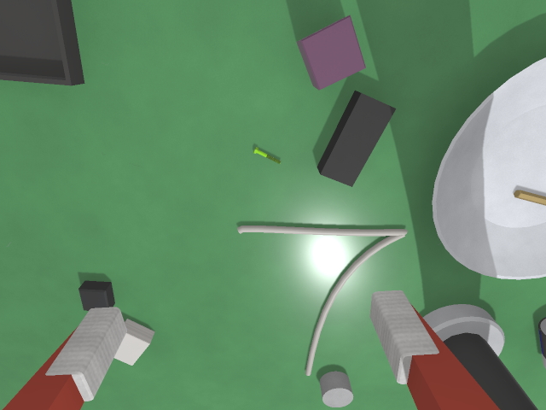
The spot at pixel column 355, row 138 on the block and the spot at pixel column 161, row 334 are 0.28 m apart.
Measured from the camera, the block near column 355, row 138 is 0.23 m away.
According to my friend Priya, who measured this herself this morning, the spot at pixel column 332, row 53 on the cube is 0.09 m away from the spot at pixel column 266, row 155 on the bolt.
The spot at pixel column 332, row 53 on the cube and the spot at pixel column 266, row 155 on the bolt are 0.09 m apart.
